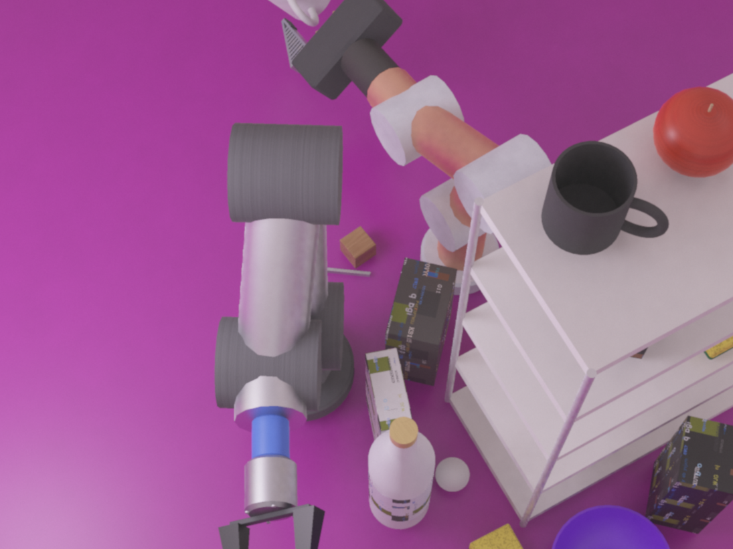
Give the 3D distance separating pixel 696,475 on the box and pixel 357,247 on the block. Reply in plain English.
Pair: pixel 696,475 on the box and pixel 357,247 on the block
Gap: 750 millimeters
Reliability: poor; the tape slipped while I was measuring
It's about 547 millimeters.
